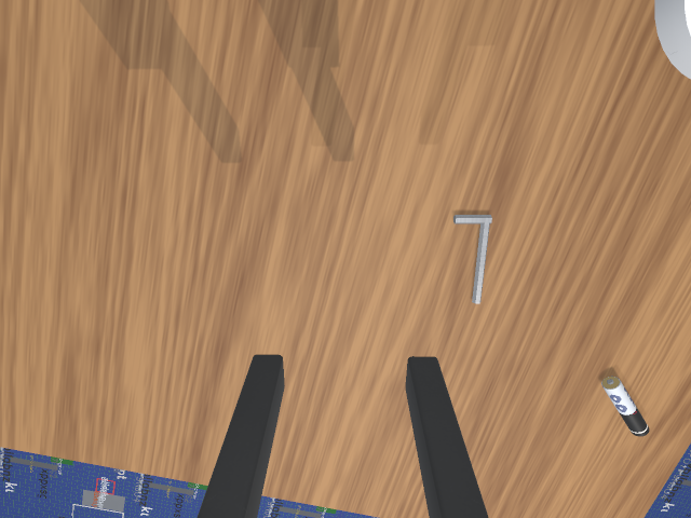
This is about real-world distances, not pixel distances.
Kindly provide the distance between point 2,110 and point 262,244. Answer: ~5.6 inches.
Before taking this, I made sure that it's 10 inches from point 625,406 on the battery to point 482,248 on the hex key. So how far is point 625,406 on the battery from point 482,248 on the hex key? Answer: 10 inches.
